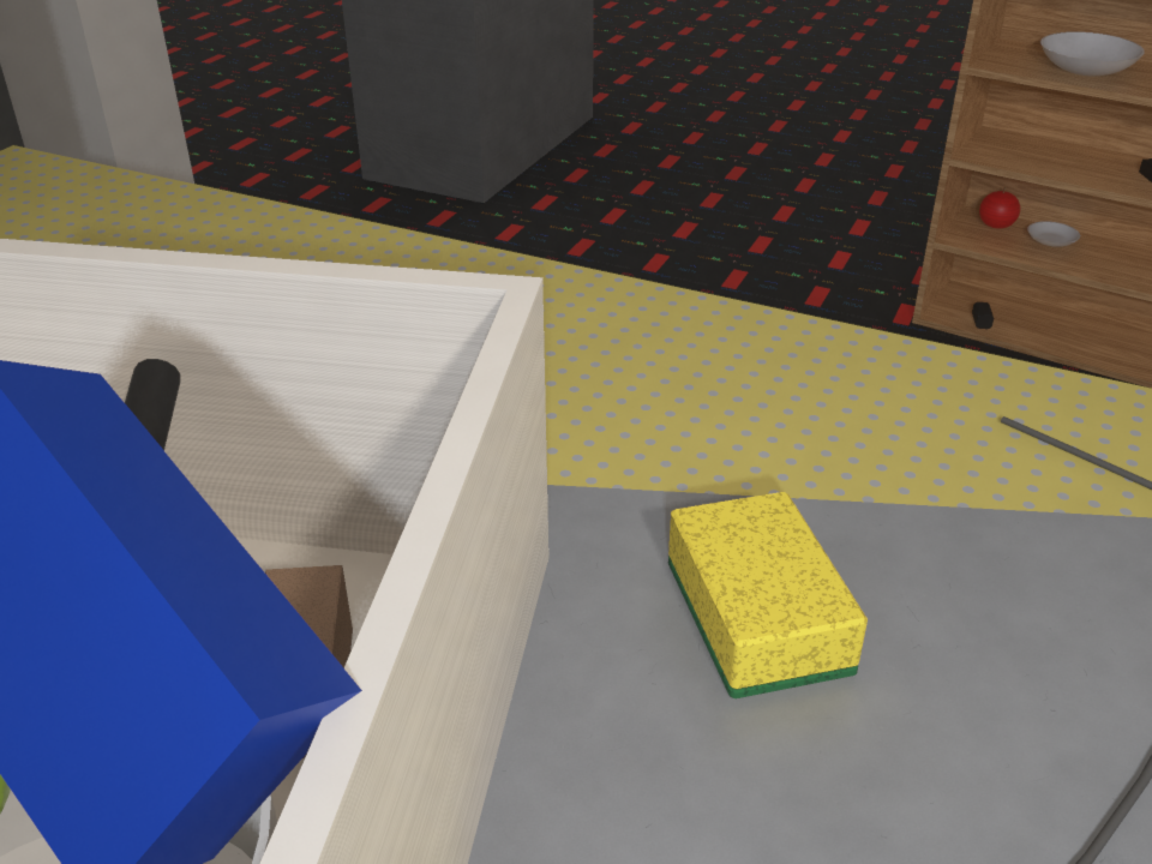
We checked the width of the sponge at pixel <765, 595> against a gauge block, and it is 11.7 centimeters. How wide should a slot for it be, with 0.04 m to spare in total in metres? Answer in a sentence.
That would be 0.157 m.
